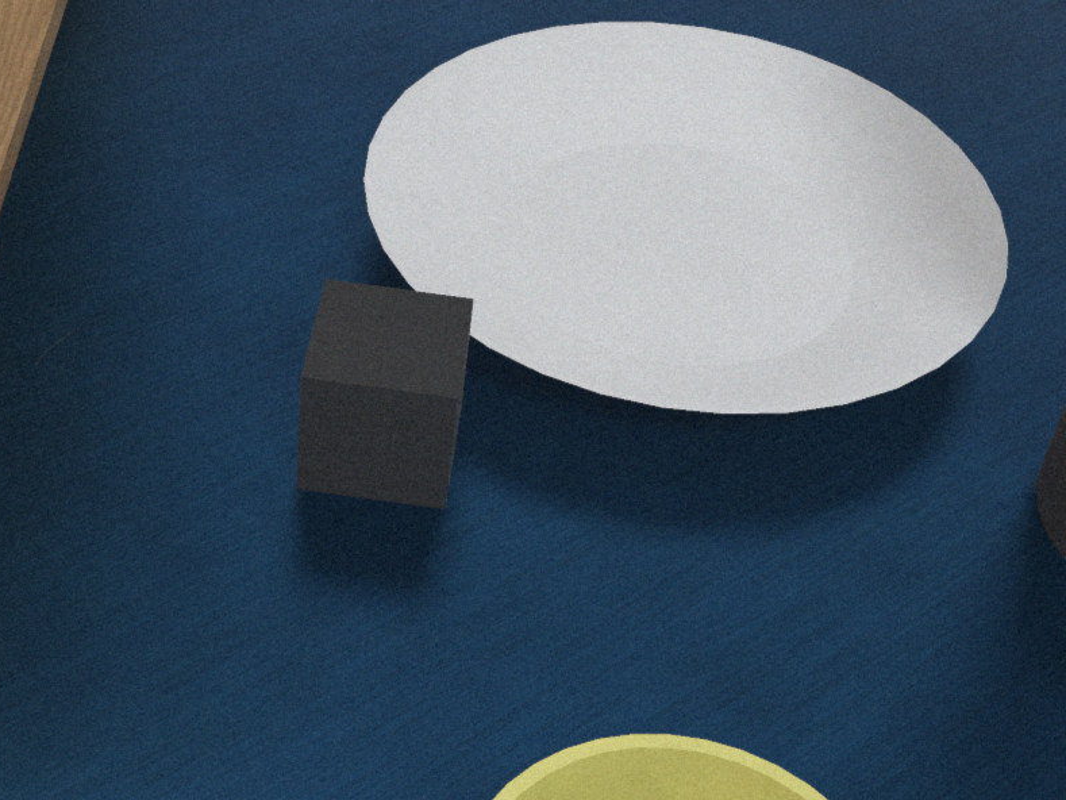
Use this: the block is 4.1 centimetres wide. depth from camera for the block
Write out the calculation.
Actual size ≈ 4.1 cm (as stated)
Opposite edges: (300, 382), (461, 404)
Size in the image = √((461 - 300)² + (404 - 382)²) = 162 px
Focal length ≈ 1970 px
Distance from the camera = focal length · actual size / size in the image = 1970 · 4.1 / 162 = 49.9 cm
